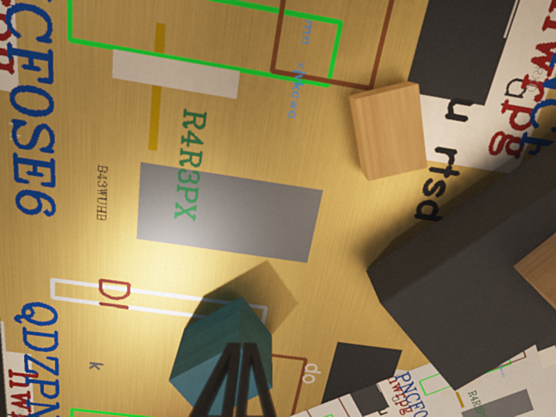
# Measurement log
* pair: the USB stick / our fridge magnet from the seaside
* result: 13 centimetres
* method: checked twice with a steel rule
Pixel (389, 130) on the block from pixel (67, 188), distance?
16.9 centimetres.
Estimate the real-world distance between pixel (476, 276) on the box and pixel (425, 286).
2.5 centimetres.
